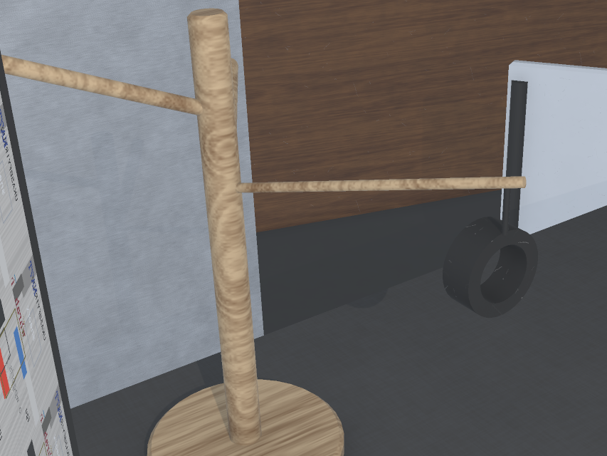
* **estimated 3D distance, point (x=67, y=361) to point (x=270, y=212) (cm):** 111.4
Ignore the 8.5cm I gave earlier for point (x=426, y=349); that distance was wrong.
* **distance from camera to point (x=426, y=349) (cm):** 70
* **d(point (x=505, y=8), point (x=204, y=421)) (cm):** 247.3
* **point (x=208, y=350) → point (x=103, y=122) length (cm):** 61.7
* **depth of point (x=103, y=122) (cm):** 174.9
